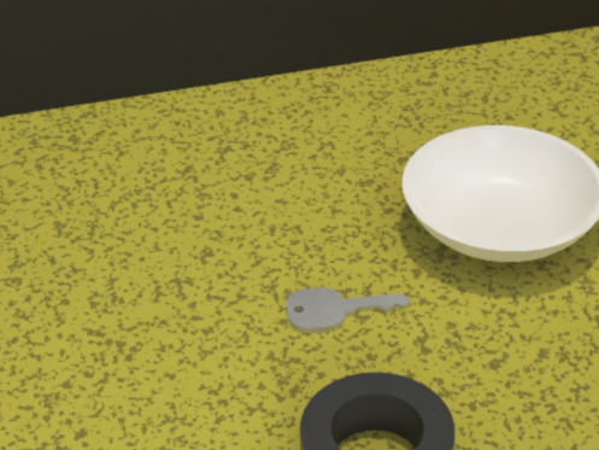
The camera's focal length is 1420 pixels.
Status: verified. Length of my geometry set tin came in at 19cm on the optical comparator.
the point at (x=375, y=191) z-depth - 61.9cm
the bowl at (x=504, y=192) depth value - 61cm
